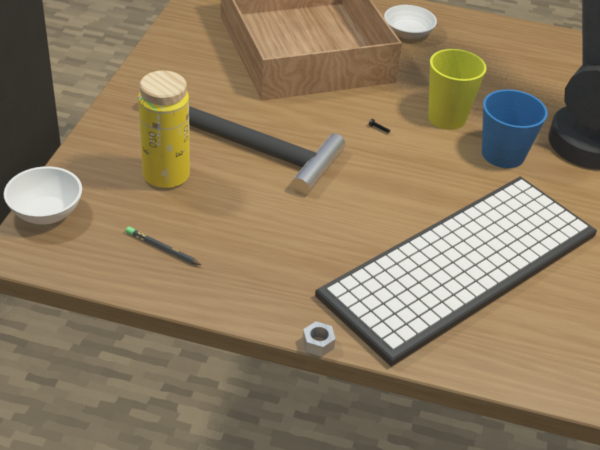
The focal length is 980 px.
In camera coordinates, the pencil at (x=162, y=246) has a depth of 116.9 cm.
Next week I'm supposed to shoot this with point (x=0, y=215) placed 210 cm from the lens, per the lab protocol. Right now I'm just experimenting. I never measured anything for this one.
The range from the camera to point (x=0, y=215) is 192.1 cm.
